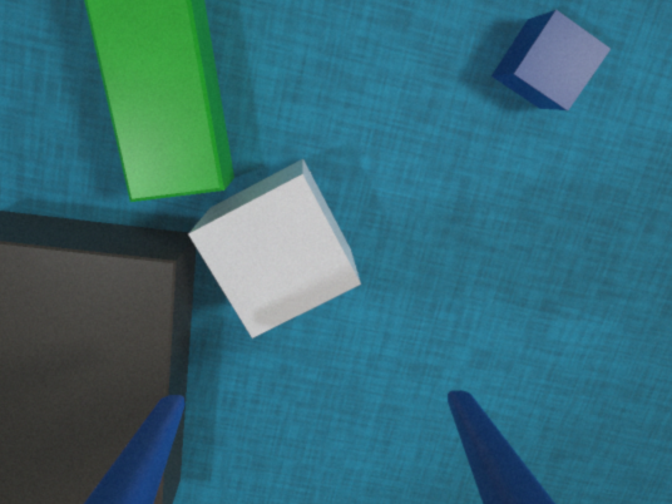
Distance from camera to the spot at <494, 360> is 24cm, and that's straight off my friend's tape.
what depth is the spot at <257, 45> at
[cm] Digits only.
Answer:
19.7
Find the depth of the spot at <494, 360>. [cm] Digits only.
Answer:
24
